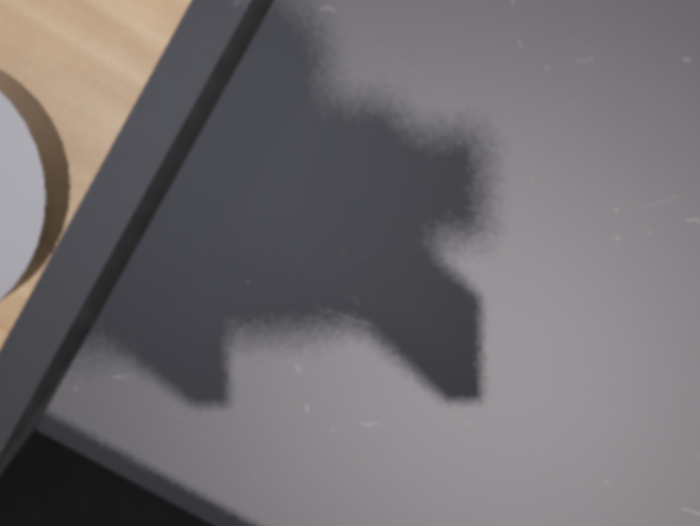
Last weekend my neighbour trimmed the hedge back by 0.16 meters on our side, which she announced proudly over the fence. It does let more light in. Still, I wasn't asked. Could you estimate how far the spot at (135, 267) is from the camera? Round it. 0.18 meters
